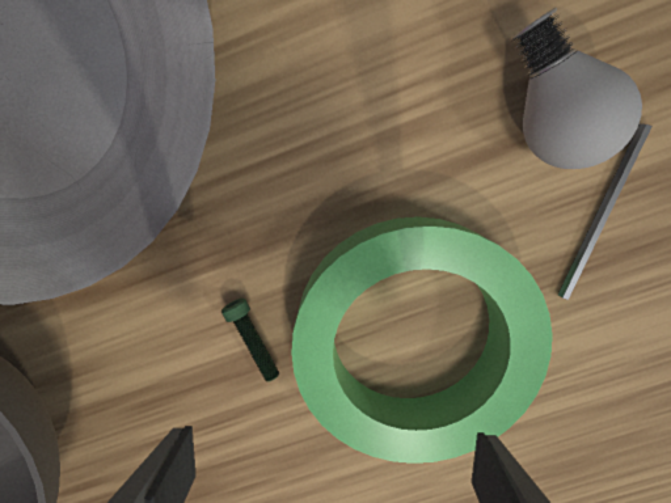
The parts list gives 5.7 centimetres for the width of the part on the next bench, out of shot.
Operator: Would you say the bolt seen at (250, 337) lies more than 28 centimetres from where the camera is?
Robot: No
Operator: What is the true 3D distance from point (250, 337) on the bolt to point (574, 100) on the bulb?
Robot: 15.9 centimetres
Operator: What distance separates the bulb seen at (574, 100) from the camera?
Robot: 13.4 centimetres
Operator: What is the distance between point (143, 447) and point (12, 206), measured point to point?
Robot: 13.4 centimetres
